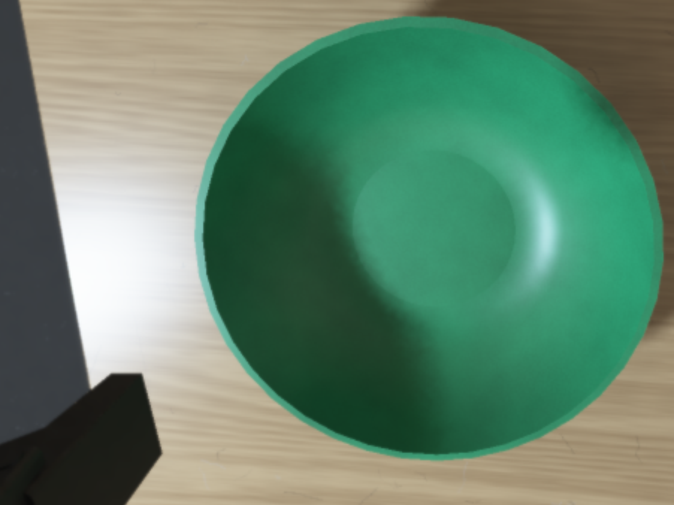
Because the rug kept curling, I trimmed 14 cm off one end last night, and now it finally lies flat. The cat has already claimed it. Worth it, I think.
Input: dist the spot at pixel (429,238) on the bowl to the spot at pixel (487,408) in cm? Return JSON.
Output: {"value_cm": 7.4}
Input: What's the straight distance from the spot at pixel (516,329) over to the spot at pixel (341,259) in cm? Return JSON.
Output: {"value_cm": 8.1}
